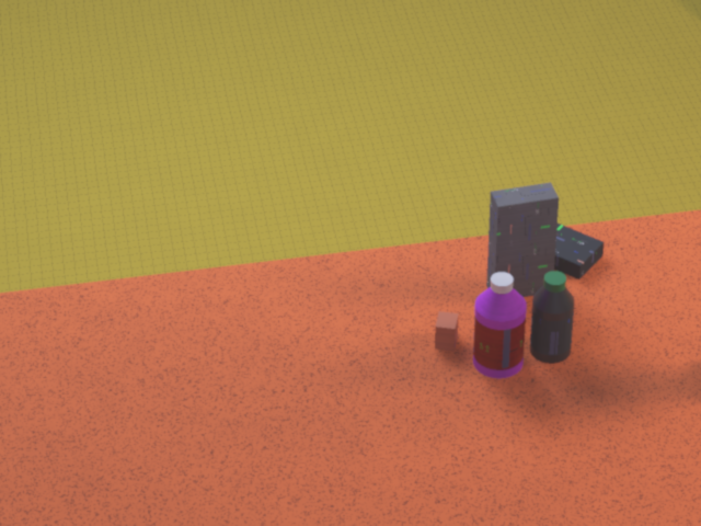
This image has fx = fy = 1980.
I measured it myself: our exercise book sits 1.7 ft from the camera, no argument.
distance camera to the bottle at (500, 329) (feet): 8.7
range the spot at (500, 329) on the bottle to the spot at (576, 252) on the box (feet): 0.9
